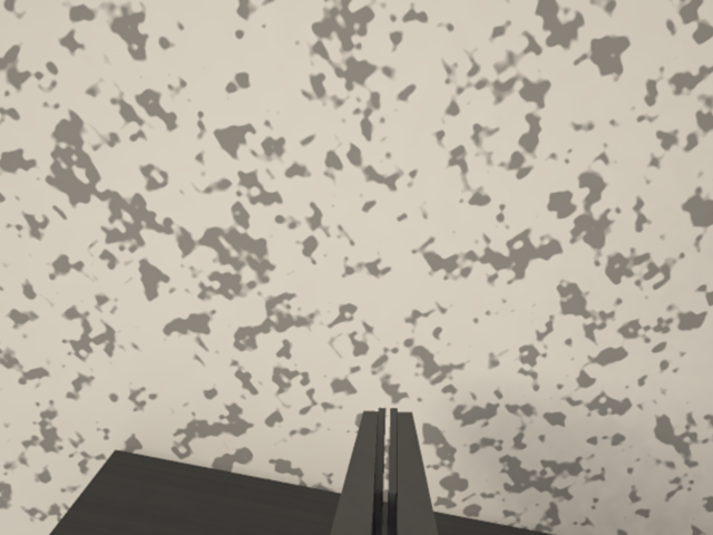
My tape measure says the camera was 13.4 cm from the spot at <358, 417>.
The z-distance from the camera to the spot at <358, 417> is 13.4 cm.
